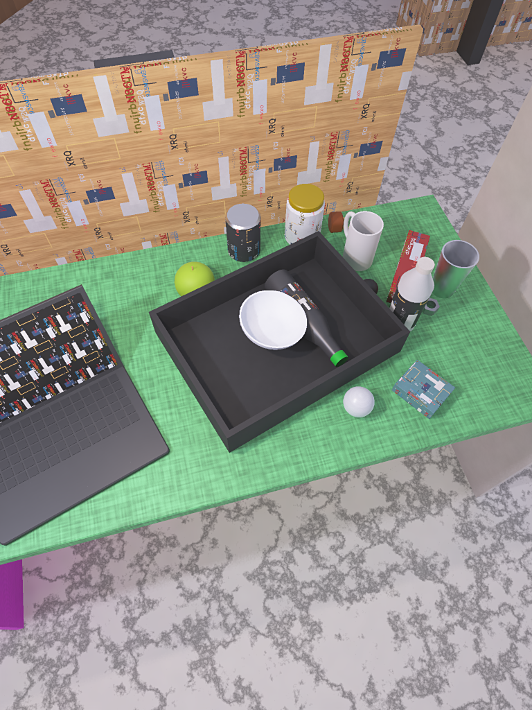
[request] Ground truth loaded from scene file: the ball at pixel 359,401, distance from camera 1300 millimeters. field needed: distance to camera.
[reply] 1300 millimeters
